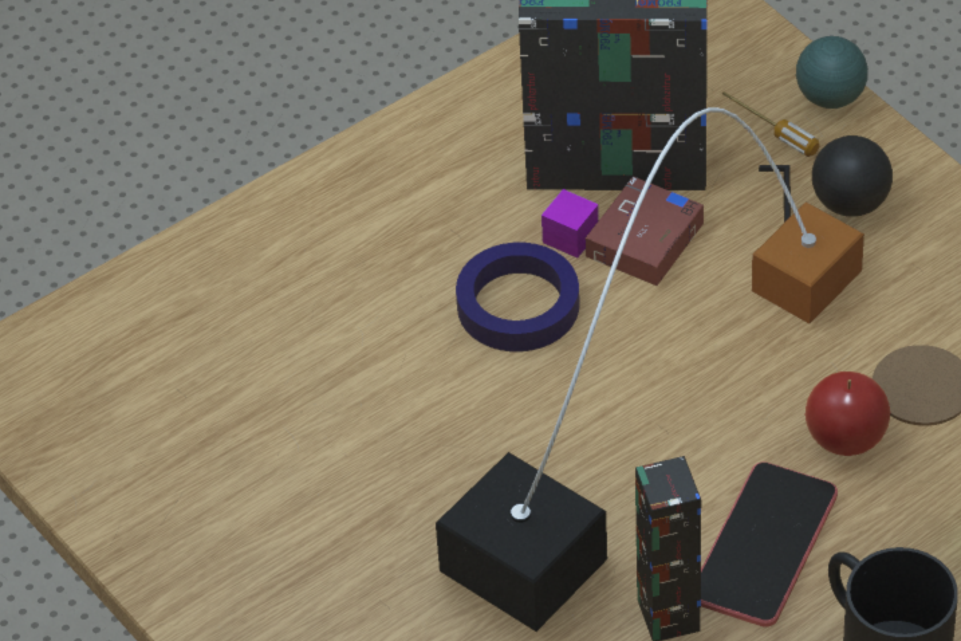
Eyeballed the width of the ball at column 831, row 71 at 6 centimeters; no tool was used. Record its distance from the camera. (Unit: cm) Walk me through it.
Physical span ≈ 6.5 cm
Edges: (796, 72), (867, 72)
Apparent span = 867 - 796 = 71 px
Focal length ≈ 3500 px
Distance = focal length · physical span / apparent span = 3500 · 6.5 / 71 = 320.4 cm
